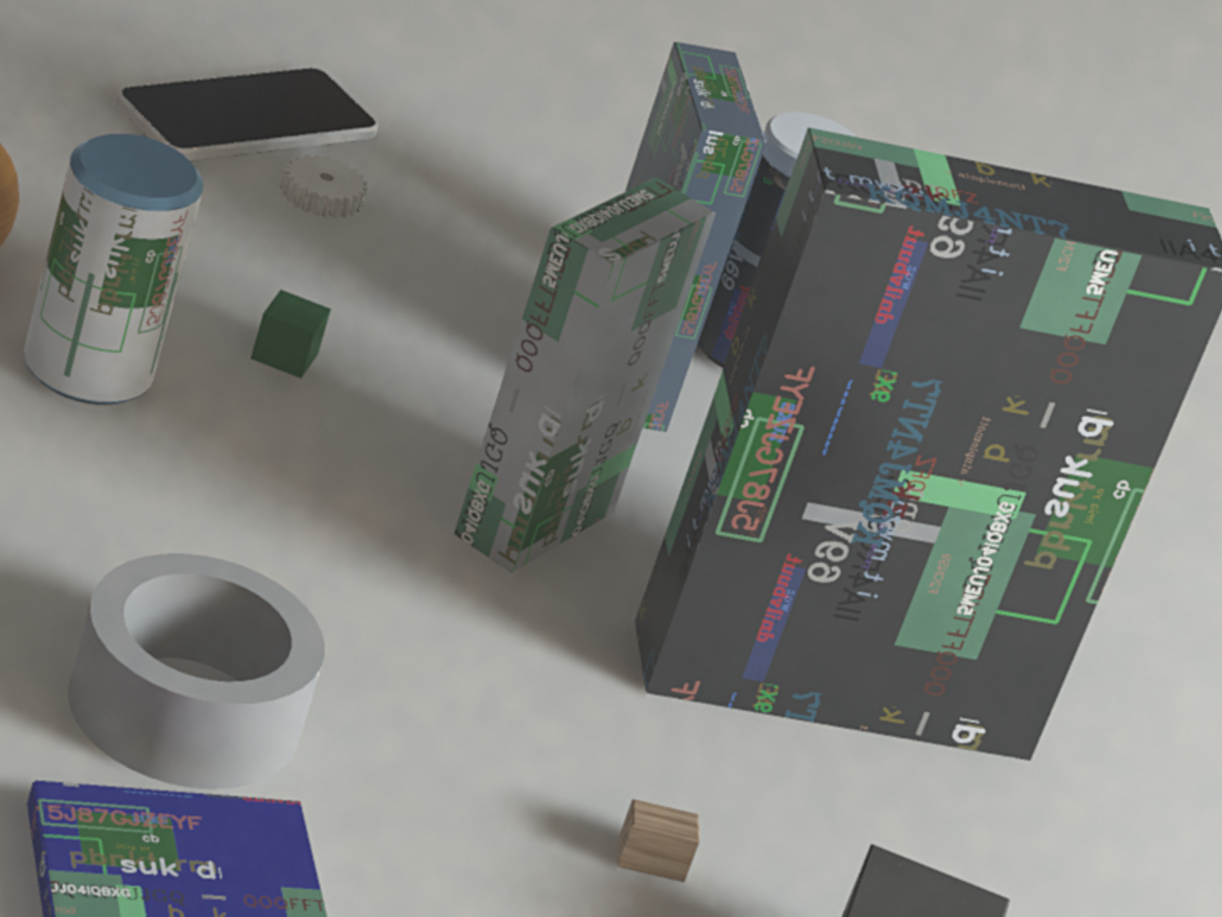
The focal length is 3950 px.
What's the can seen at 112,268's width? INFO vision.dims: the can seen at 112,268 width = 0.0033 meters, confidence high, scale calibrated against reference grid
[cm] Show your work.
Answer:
0.0033 meters can't be right, so I'll go by the picture.
Distance from the camera ≈ 192.0 cm
Edges: (47, 253), (177, 285)
Span in pixels = √((177 − 47)² + (285 − 253)²) = 134 px
True span = distance from the camera × span in pixels / focal length = 192.0 × 134 / 3950 = 6.5 cm
